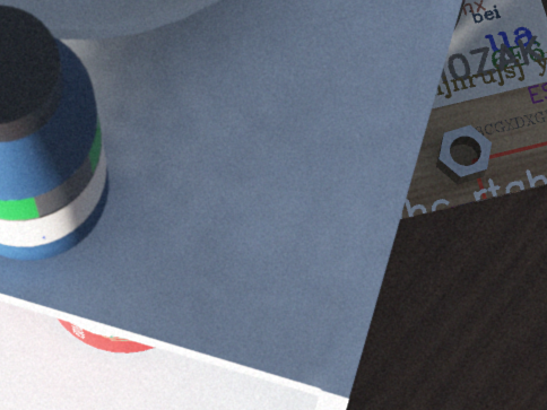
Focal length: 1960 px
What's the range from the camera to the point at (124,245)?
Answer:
about 54.1 centimetres
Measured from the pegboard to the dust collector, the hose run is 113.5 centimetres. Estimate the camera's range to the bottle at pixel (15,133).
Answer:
about 45.9 centimetres
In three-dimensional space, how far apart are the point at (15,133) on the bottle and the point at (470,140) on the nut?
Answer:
about 60 centimetres
